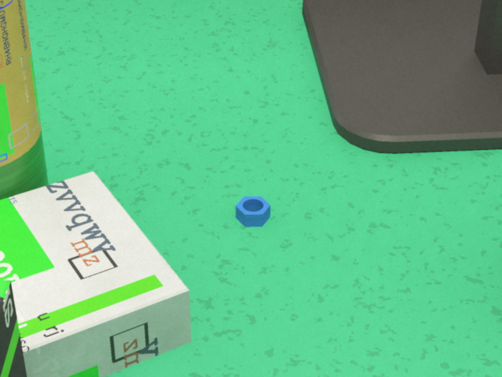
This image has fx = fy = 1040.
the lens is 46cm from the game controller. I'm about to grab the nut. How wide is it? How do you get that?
Distance from the camera ≈ 43.9 cm
Opposite edges: (236, 211), (270, 211)
Apparent span = 270 - 236 = 34 px
Physical span = distance from the camera * apparent span / focal length = 43.9 * 34 / 1040 = 1.4 cm
